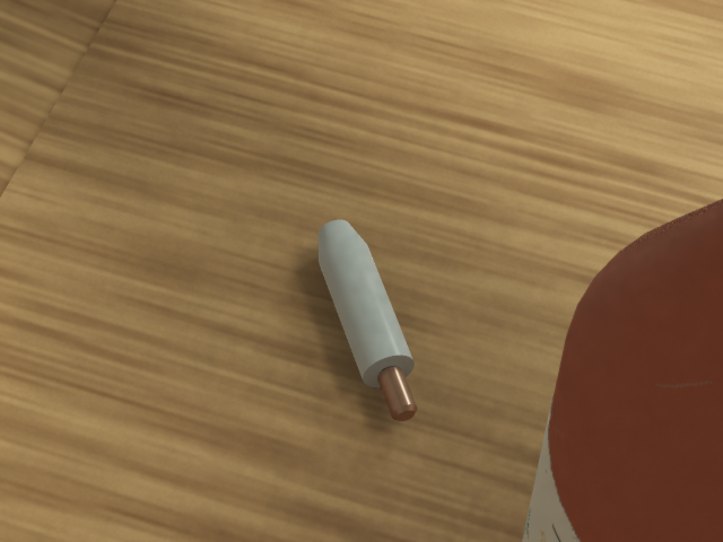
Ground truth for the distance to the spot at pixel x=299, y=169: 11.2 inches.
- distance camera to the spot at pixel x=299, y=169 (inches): 11.2
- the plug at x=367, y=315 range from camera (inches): 10.2
